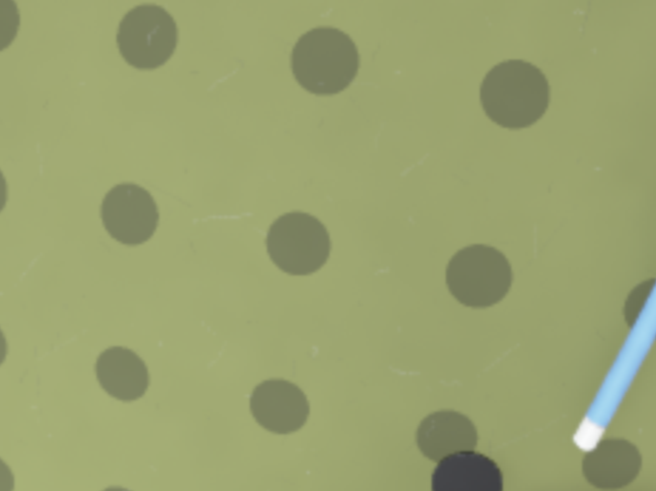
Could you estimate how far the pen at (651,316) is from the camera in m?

The camera is 0.224 meters from the pen at (651,316).

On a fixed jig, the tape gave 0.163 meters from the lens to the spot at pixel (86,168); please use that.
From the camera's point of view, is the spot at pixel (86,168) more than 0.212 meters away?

nope

